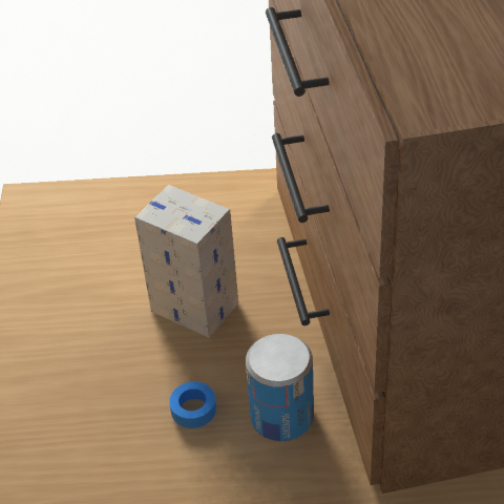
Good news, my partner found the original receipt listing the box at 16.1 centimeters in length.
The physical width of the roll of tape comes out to 4.7 centimeters.
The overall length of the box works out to 16.1 centimeters.
